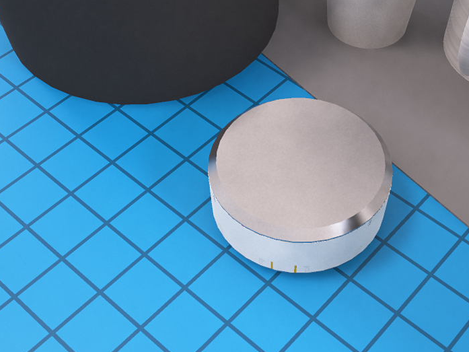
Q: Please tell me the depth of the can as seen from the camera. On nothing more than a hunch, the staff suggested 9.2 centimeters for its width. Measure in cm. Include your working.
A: Real size ~ 8.1 cm
Edges: (209, 185), (391, 185)
Apparent size = 391 - 209 = 182 px
Focal length ~ 650 px
Depth = focal length * real size / apparent size = 650 * 8.1 / 182 = 28.9 cm
